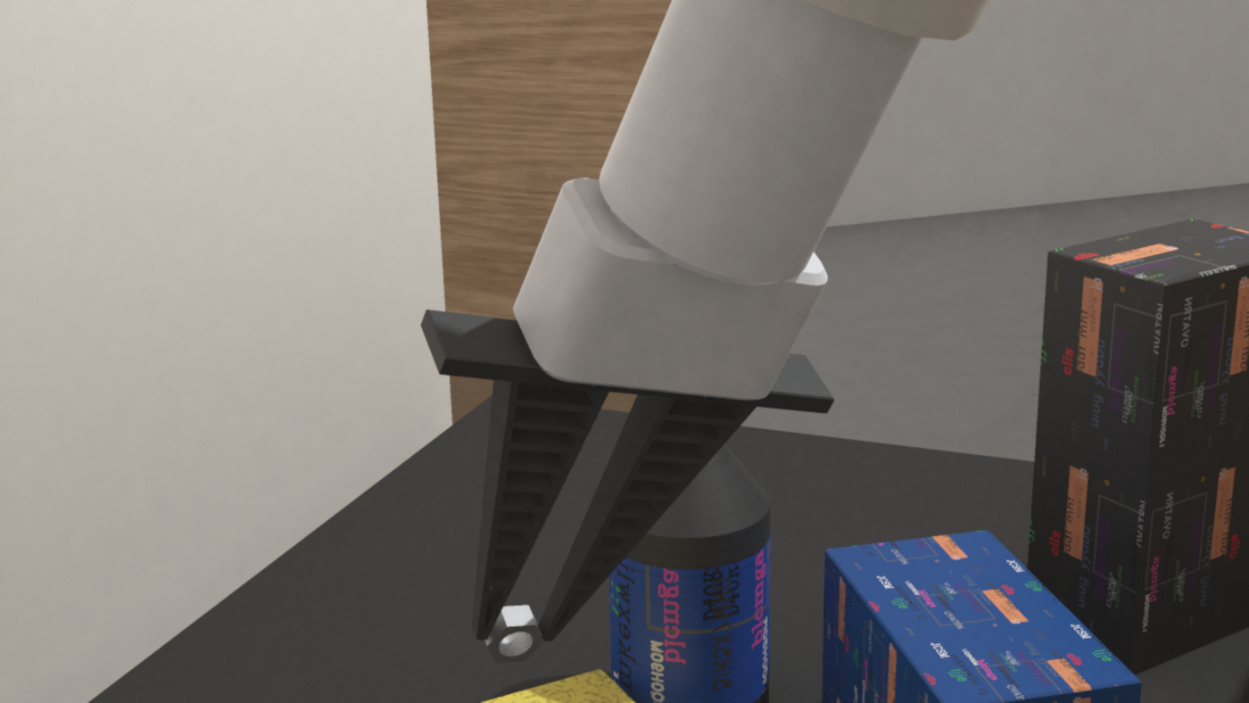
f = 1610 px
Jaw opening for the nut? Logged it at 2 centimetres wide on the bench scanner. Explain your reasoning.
True size = 2.0 cm (from the question)
No estimate is needed, so the answer is 2.0 cm.
